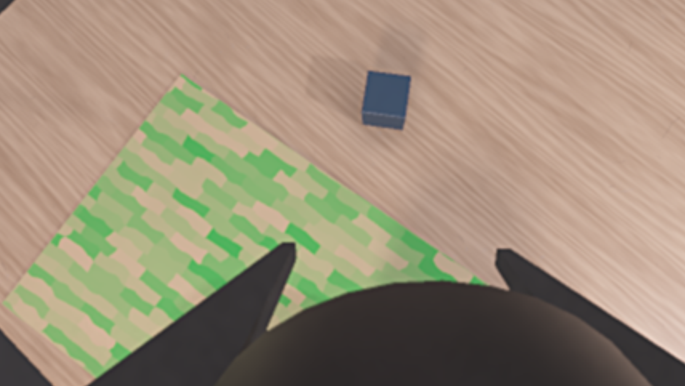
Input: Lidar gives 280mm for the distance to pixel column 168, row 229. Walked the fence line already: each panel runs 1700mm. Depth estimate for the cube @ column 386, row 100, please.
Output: 250mm.
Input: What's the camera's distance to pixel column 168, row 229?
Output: 280mm.
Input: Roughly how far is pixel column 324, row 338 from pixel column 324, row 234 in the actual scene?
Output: 228mm.
